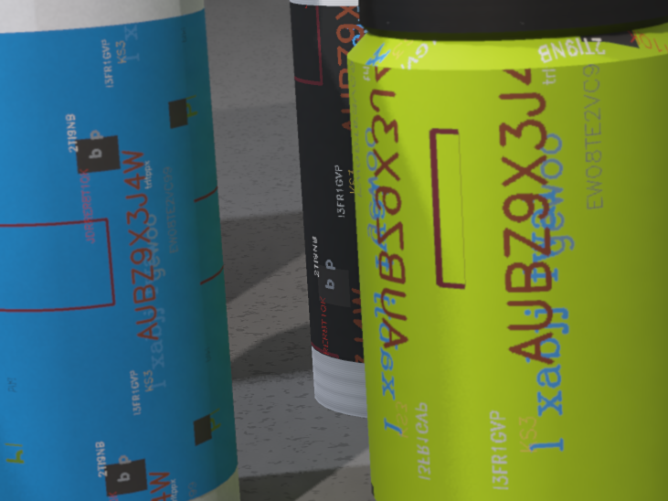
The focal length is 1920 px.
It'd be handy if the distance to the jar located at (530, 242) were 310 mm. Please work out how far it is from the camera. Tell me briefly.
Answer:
Its depth is about 382 mm.
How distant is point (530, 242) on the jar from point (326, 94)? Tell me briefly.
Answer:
123 mm or so.
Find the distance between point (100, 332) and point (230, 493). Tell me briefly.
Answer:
About 53 mm.
